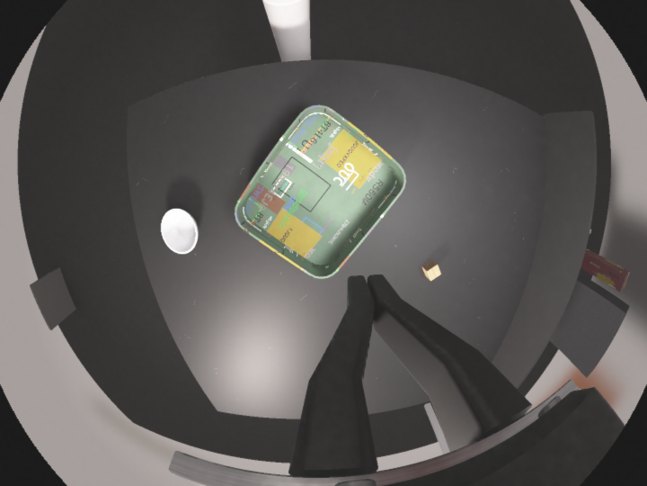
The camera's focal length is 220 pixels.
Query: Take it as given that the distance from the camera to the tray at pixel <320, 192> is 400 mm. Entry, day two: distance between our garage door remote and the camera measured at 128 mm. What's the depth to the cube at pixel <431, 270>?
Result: 434 mm
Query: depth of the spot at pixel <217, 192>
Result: 393 mm
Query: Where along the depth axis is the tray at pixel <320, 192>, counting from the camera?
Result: 400 mm
